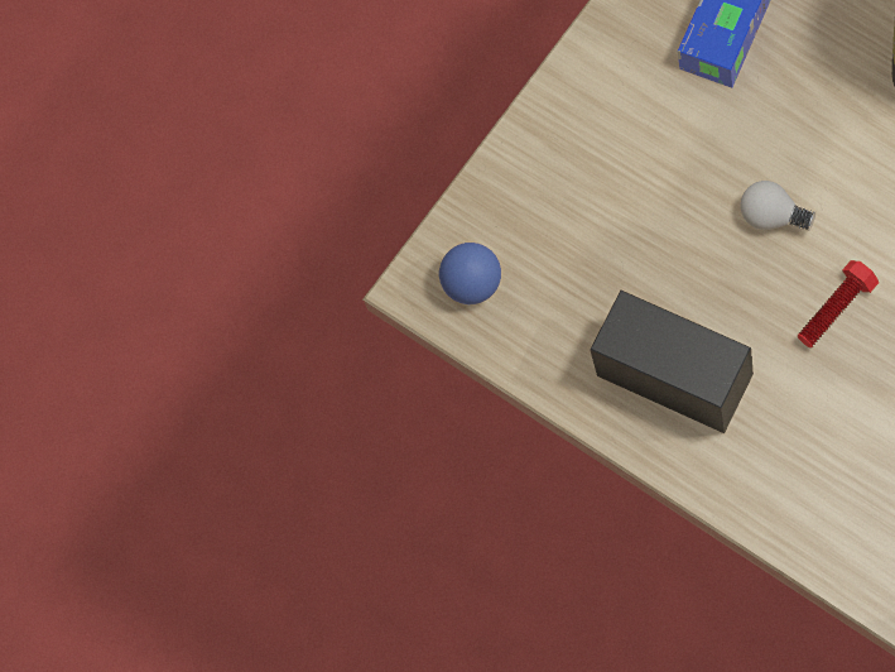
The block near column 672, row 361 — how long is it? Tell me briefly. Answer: Looks like 0.12 meters.
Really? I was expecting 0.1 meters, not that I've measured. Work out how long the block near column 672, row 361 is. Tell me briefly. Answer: I make the block near column 672, row 361 about 0.12 meters.
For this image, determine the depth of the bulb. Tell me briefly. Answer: Approximately 2.02 meters.
